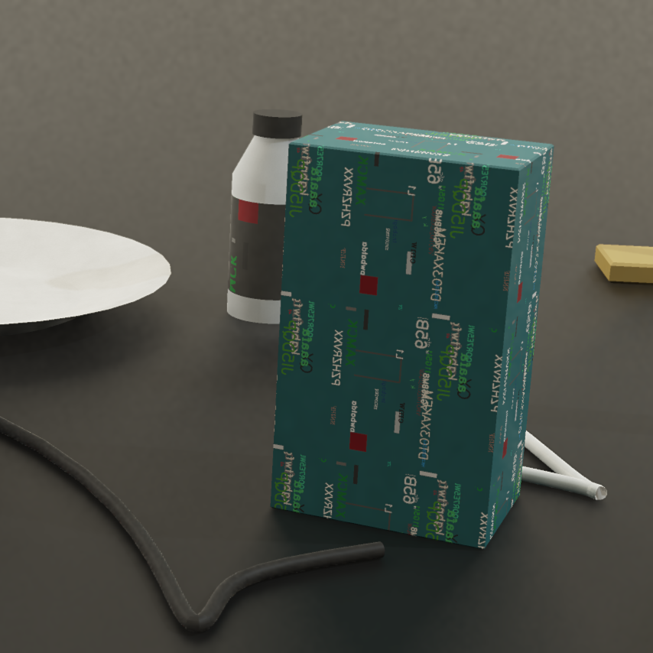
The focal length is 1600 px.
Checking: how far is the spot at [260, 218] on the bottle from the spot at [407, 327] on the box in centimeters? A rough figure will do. It's about 32 cm.
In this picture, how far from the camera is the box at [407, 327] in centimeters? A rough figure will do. Roughly 66 cm from the viewpoint.
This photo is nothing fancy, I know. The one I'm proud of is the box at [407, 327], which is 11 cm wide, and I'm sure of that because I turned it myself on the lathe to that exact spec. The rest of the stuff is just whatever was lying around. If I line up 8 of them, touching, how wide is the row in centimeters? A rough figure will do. Going by the figure you gave, it's 88 cm.
